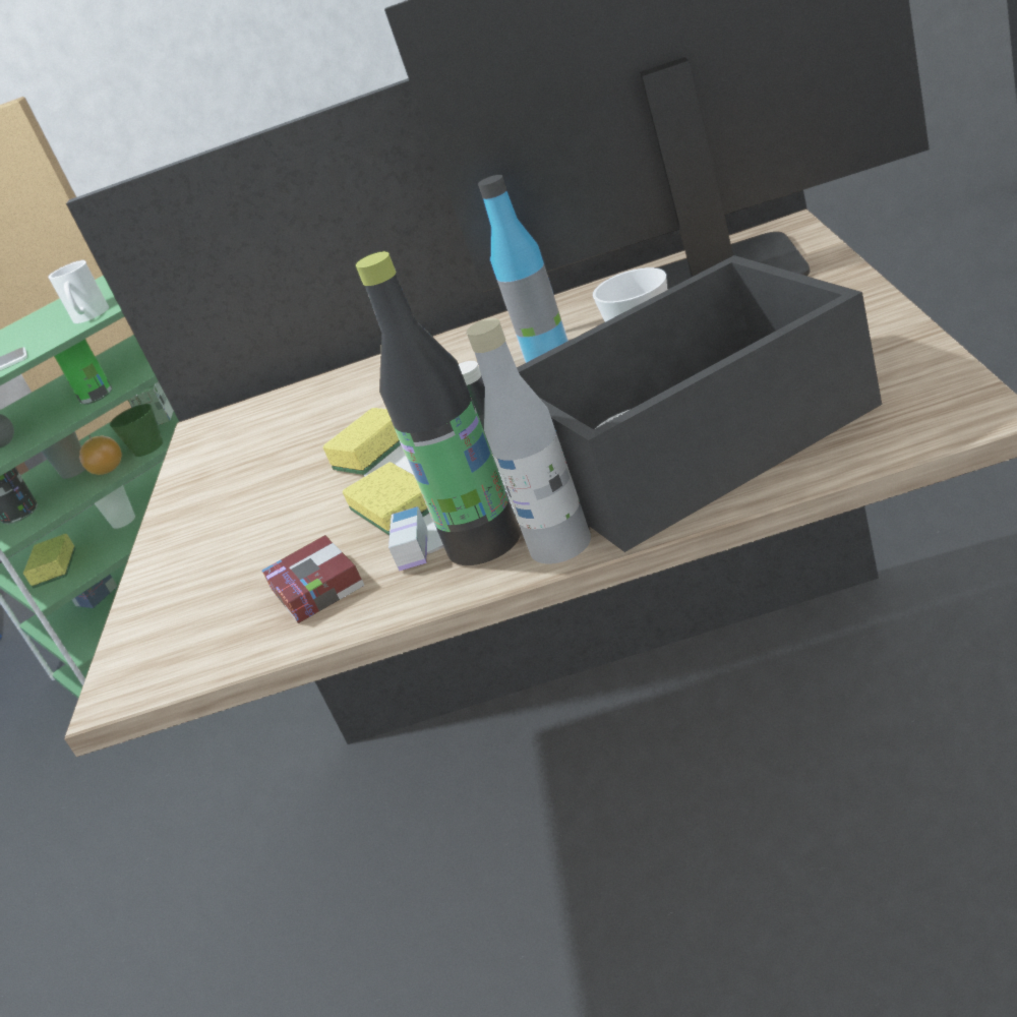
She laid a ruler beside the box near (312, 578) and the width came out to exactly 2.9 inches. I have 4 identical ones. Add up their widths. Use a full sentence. It works out to 11.6 inches.
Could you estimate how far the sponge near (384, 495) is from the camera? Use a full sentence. The sponge near (384, 495) has a depth from the camera of 47.3 inches.
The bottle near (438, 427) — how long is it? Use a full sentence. Along its longest axis, the bottle near (438, 427) measures 11.6 inches.
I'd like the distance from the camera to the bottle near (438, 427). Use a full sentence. The distance between the lens and the bottle near (438, 427) is 39.9 inches.
